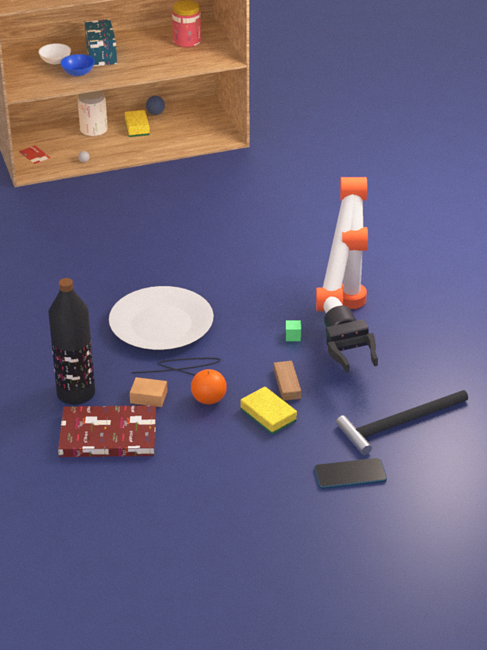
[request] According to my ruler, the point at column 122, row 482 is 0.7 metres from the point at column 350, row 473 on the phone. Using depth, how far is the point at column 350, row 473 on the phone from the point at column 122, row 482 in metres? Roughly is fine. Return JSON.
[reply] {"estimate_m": 0.7}
